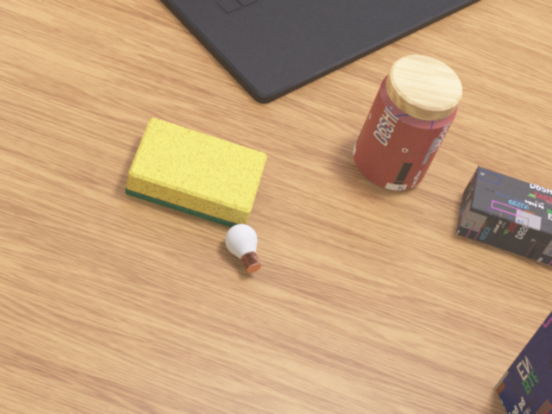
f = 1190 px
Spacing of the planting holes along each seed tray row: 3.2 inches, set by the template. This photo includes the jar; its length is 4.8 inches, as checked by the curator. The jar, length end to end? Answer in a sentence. The answer is 4.8 inches.
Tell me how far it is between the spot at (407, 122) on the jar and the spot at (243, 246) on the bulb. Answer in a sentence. It comes to 6.8 inches.
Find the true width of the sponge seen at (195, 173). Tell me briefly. 2.8 inches wide.
